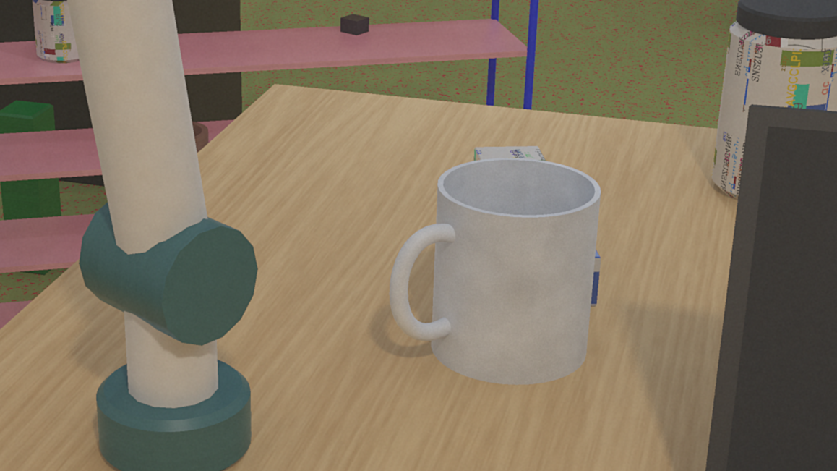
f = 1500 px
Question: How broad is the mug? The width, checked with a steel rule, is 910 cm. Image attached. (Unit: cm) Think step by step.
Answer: 910 cm can't be right, so I'll go by the picture.
Depth ≈ 80.9 cm
Endpoints: (395, 260), (592, 278)
Size in pixels = √((592 − 395)² + (278 − 260)²) = 198 px
True size = depth × size in pixels ÷ focal length = 80.9 × 198 ÷ 1500 = 10.7 cm
